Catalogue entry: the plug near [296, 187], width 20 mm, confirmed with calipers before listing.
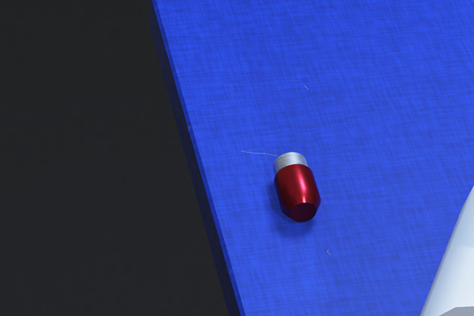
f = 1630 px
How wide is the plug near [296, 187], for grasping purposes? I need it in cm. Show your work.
Actual span = 2.0 cm (from the question)
No estimate is needed, so the answer is 2.0 cm.
